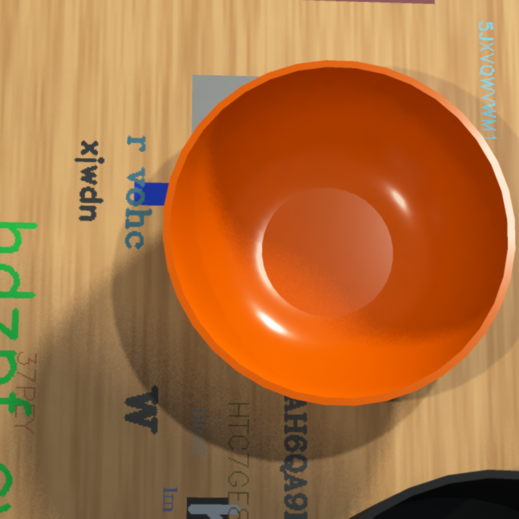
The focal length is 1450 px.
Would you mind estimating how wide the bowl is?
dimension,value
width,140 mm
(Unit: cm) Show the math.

Real size = 14.0 cm (your figure)
Answer: 14.0 cm
